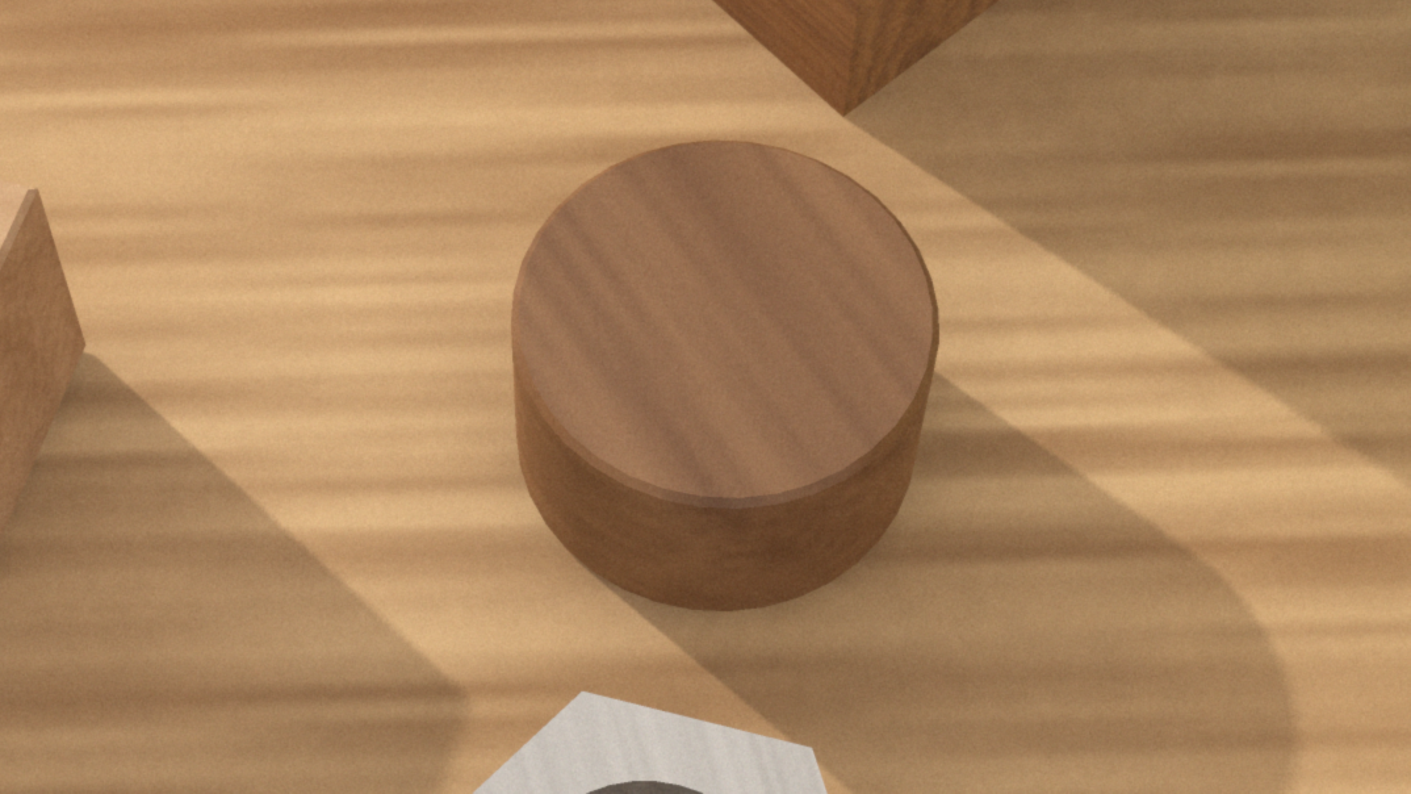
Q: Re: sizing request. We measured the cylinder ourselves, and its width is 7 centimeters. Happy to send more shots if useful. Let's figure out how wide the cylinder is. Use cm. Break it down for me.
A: True size = 7.0 cm, as given
Answer: 7.0 cm
